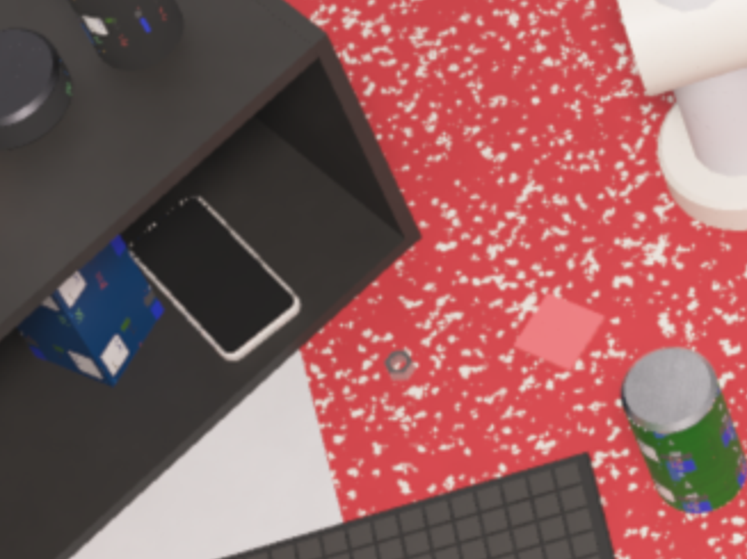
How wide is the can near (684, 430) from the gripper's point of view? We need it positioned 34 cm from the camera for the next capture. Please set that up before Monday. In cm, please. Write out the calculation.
Depth: about 222.8 cm
Endpoints: (641, 447), (728, 413)
Span in the image = sqrt((728 - 641)^2 + (447 - 413)^2) = 93 px
Focal length: about 3340 px
Real span = depth * span in the image / focal length = 222.8 * 93 / 3340 = 6.2 cm
